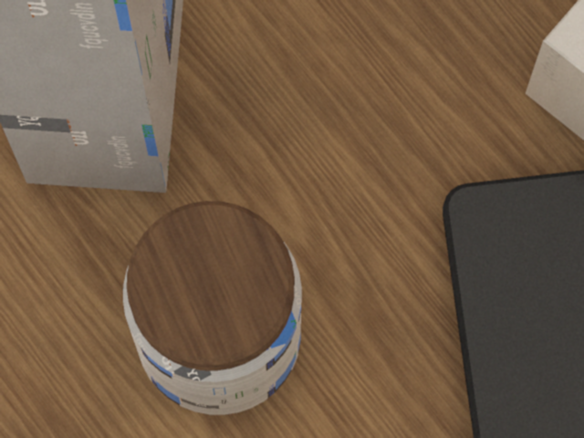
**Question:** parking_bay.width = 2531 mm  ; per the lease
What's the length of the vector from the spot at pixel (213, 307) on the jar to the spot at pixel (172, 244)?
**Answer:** 26 mm

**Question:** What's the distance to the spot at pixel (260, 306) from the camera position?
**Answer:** 744 mm

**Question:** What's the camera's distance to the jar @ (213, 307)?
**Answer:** 744 mm

